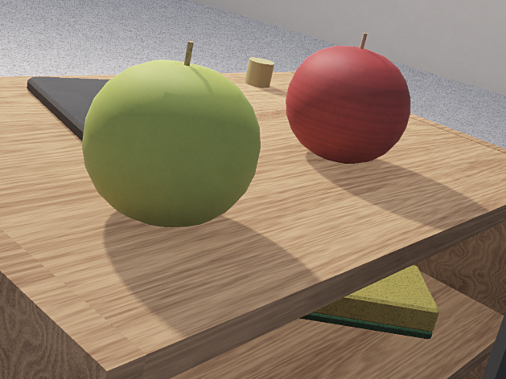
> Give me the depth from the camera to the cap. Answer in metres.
About 0.586 m from the camera.
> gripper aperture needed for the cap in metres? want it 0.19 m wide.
Approximately 0.021 m.
